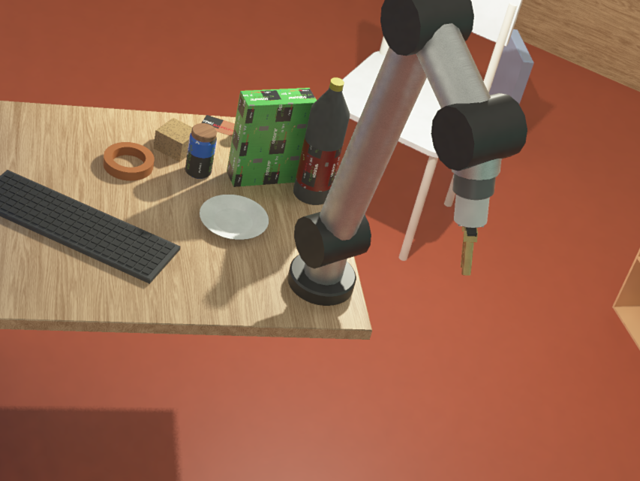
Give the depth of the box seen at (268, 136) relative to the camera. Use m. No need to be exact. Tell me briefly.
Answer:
That's 2.7 meters.
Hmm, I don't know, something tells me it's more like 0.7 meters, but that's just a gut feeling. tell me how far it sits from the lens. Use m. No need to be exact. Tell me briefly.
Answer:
Approximately 2.7 meters.
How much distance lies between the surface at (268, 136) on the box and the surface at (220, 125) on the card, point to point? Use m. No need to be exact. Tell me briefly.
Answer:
Roughly 0.3 meters in a straight line.
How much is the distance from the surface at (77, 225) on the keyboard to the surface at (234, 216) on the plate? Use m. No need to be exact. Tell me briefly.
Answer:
About 0.4 meters.
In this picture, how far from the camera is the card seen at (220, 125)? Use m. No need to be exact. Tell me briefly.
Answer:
Looks like 2.9 meters.
